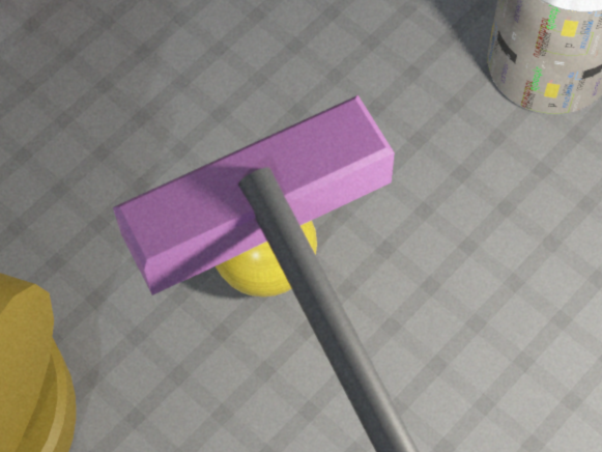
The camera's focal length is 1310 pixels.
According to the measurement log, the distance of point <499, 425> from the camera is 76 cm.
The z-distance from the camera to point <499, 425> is 76 cm.
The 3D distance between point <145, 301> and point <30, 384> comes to 12 cm.
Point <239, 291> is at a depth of 80 cm.
